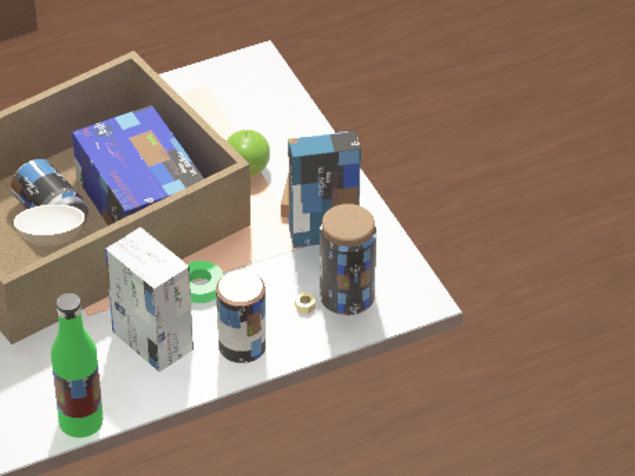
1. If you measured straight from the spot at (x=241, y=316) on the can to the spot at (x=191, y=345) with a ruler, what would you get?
0.11 m
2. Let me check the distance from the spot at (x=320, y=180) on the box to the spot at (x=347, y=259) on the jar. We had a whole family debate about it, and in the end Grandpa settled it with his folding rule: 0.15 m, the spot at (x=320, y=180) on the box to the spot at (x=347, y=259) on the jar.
0.15 m
